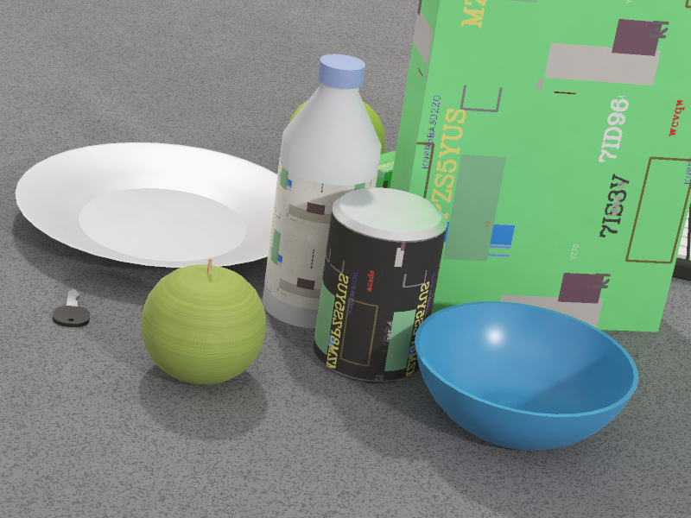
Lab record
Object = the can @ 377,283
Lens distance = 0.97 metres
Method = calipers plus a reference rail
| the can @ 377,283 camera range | 0.97 metres |
